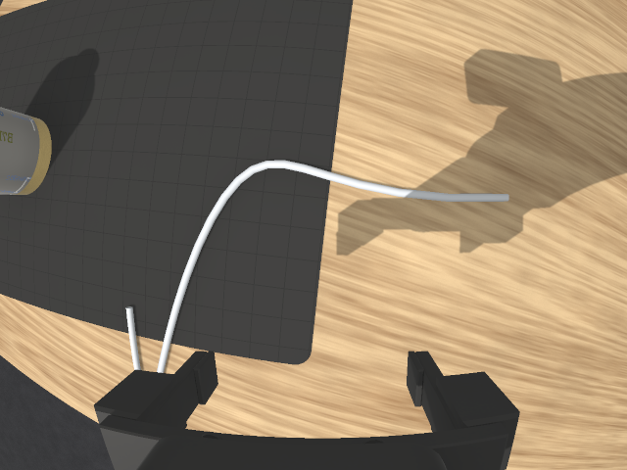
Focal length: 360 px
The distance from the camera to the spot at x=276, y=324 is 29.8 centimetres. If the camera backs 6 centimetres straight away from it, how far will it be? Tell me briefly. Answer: It works out to 35.8 centimetres.
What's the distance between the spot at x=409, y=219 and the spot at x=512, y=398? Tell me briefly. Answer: It comes to 20.8 centimetres.
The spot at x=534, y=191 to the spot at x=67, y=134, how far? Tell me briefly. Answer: I get 45.7 centimetres.
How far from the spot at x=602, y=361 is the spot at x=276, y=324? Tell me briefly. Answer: I get 34.5 centimetres.
